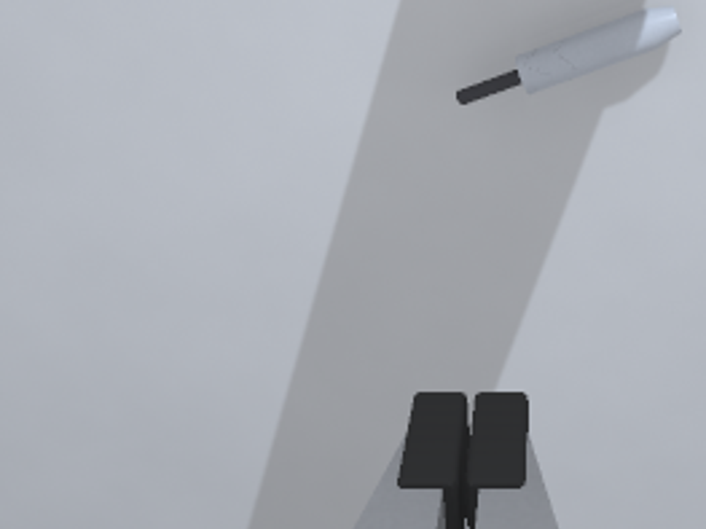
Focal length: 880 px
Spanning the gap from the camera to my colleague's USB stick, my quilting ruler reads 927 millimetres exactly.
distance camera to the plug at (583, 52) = 206 millimetres
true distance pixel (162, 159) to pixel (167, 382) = 82 millimetres
